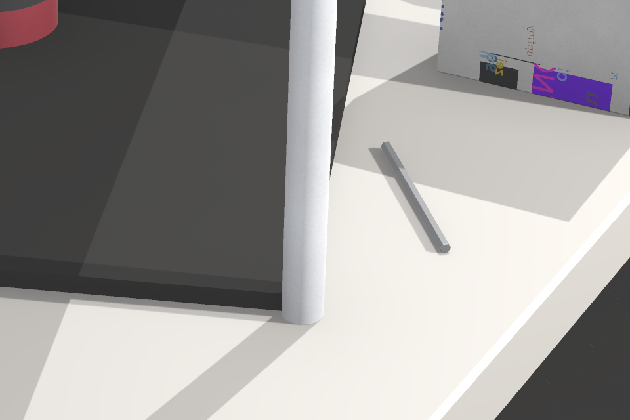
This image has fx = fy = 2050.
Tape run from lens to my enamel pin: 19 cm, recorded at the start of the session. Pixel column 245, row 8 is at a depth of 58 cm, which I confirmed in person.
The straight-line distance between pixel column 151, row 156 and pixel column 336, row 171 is 4.6 cm.
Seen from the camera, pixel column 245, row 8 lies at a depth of 58 cm.
